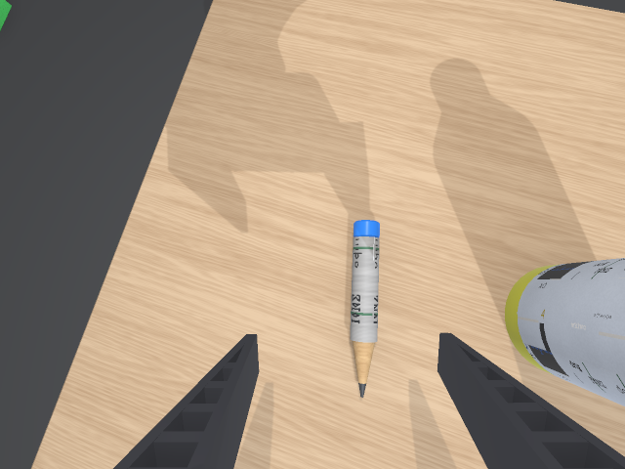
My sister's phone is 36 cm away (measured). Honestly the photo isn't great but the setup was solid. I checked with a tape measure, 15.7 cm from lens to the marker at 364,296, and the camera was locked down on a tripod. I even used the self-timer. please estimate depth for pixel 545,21 Pixel 545,21 has a depth from the camera of 18.1 cm.
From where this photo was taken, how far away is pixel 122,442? Pixel 122,442 has a depth from the camera of 17.2 cm.
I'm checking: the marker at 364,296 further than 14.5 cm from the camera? yes
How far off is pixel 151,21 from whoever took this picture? Measured from the camera, pixel 151,21 is 96.6 cm away.
